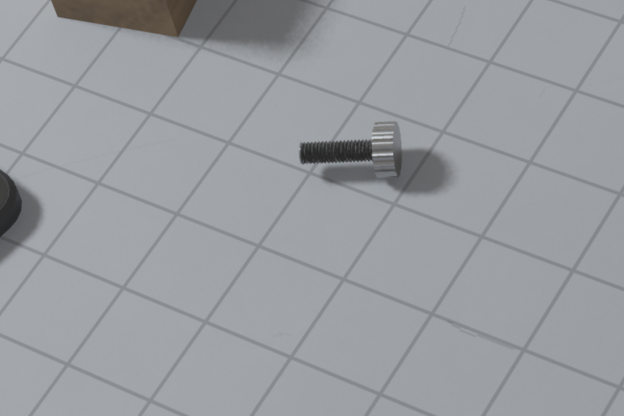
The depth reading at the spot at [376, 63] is 62.3 centimetres.
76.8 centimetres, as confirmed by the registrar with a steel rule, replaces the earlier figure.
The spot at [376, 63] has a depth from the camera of 76.8 centimetres.
